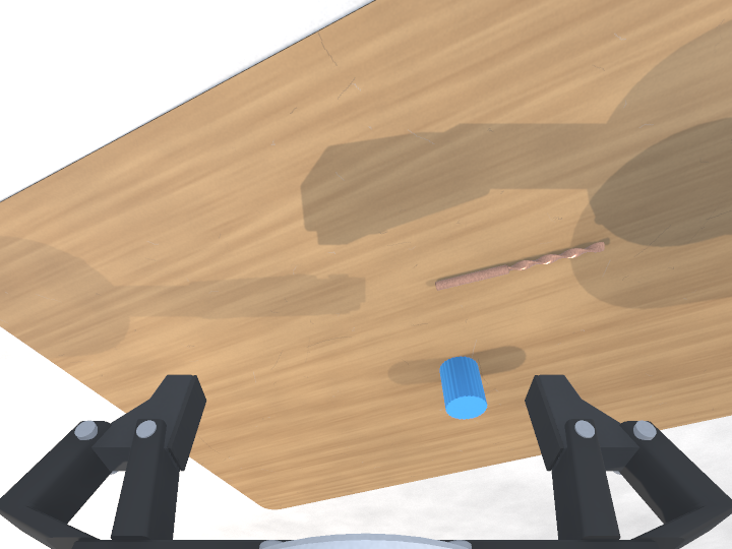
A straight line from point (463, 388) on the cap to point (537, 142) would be 10.1cm long.
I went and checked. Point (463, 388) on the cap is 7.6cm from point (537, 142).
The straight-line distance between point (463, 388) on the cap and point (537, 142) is 7.6cm.
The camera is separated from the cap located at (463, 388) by 13.8cm.
